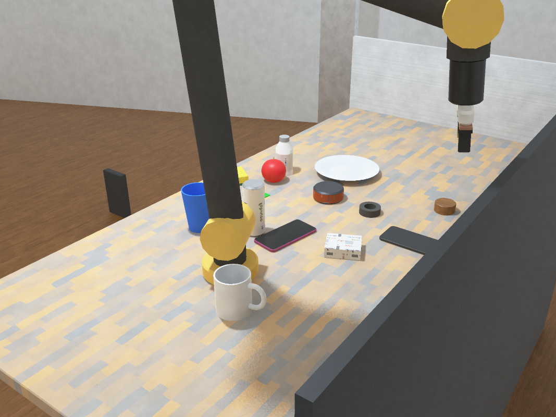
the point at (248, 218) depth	1217 mm
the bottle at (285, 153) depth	1694 mm
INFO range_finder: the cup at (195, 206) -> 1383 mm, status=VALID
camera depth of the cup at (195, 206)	1383 mm
